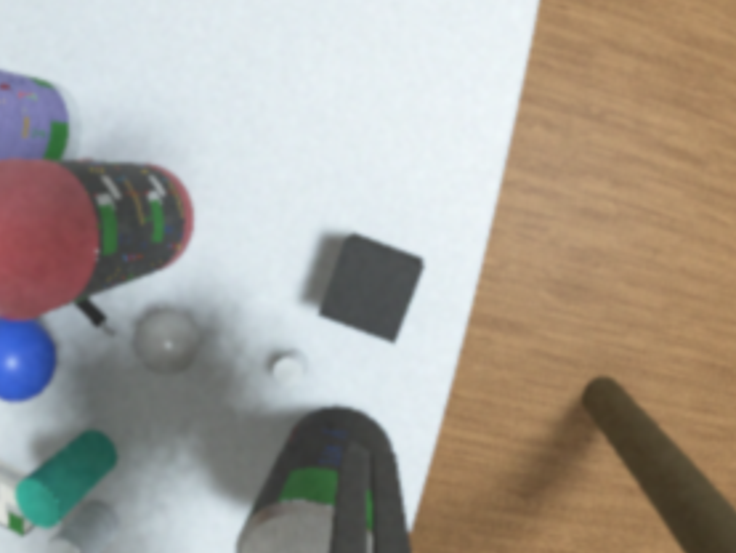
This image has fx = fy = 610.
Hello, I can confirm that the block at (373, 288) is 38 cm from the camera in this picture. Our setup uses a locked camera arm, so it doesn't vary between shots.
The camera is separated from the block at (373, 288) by 38 cm.
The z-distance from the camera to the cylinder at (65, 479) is 39.3 cm.
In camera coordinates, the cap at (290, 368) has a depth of 42.1 cm.
